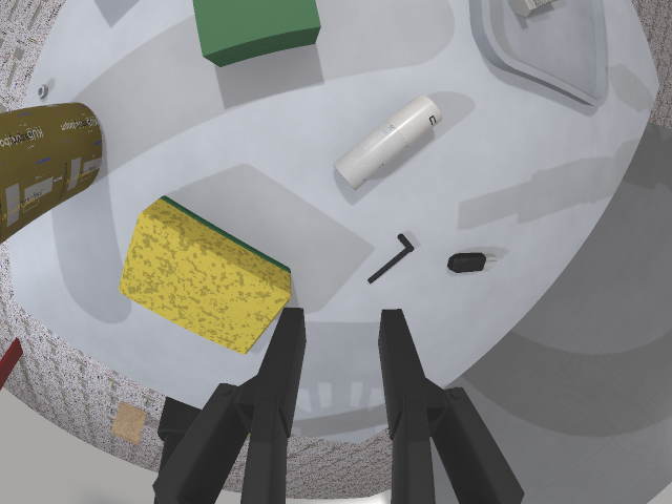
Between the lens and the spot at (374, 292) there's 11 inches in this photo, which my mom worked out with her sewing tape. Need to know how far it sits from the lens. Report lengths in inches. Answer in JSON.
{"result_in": 11}

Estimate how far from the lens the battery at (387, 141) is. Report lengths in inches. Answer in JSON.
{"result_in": 7.1}

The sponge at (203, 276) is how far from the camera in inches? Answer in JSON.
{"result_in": 7.5}

